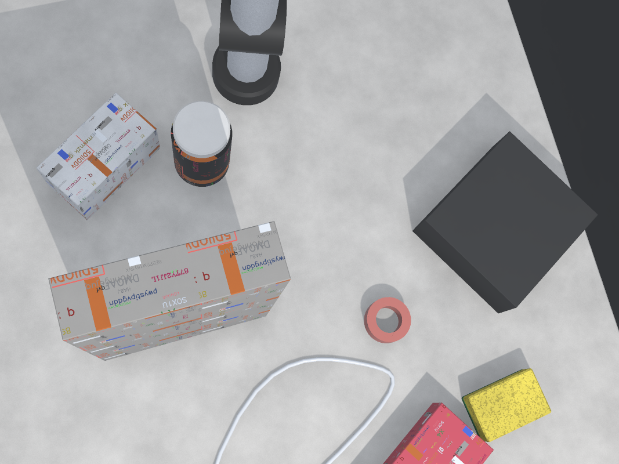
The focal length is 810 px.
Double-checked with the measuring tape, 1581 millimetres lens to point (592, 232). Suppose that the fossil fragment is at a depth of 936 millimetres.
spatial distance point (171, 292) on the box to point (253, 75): 478 millimetres
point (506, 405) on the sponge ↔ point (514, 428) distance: 35 millimetres
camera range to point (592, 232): 1581 millimetres
